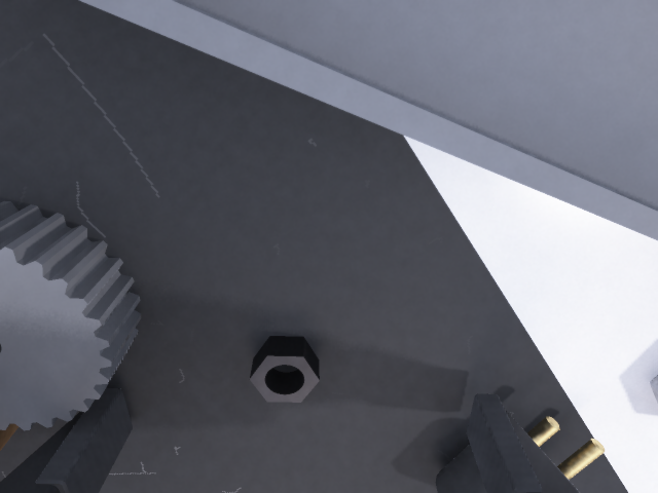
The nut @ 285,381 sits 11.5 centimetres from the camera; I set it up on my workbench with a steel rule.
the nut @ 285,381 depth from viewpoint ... 11.5 centimetres
